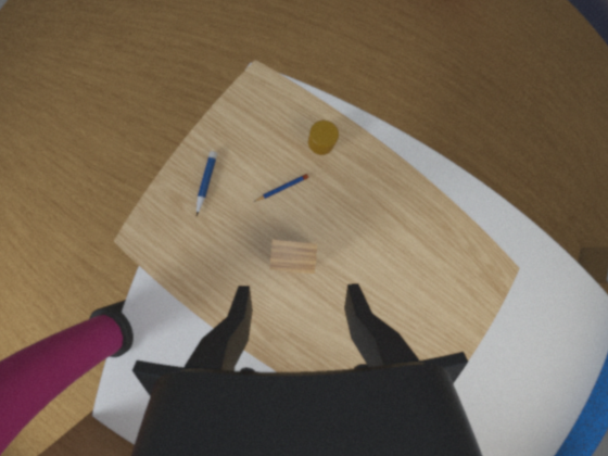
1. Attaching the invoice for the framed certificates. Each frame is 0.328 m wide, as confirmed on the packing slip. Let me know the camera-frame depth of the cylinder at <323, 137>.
0.38 m
